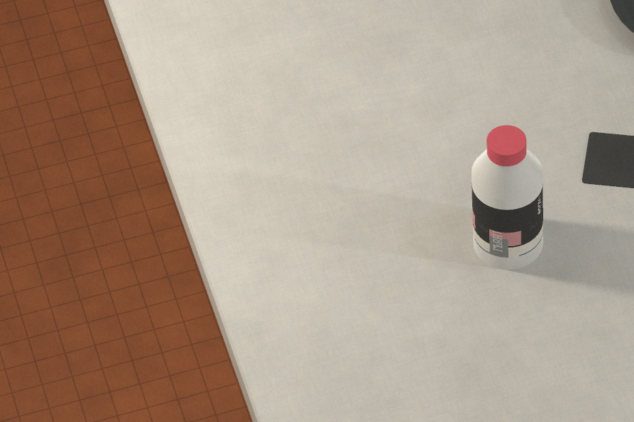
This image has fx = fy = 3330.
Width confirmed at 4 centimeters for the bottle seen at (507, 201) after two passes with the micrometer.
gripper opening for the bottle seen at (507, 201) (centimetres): 4
